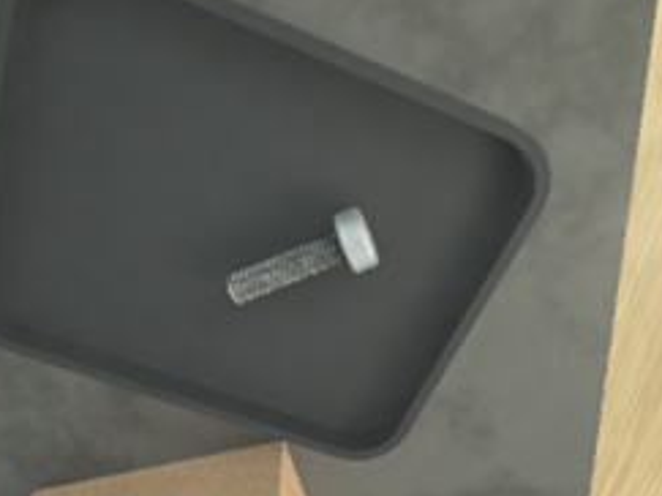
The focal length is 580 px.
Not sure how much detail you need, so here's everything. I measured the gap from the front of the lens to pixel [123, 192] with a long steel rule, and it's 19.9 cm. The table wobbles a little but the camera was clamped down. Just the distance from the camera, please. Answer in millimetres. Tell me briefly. In camera coordinates, pixel [123, 192] has a depth of 199 millimetres.
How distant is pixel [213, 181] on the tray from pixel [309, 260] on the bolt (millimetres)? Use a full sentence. The segment joining pixel [309, 260] on the bolt and pixel [213, 181] on the tray has a length of 42 millimetres.
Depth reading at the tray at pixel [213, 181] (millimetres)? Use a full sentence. The camera sees the tray at pixel [213, 181] at a depth of 198 millimetres.
